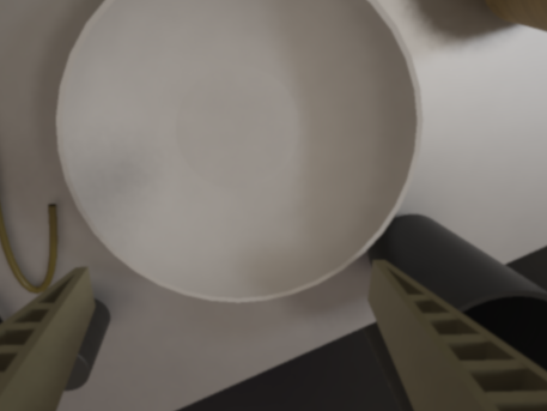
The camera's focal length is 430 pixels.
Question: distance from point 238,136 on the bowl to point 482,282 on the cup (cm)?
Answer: 15.8 centimetres

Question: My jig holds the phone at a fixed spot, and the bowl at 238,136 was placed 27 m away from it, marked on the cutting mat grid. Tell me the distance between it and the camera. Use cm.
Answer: That 27 m doesn't fit this picture. I'd estimate 27.4 centimetres.

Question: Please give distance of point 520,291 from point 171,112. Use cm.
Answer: 20.8 centimetres

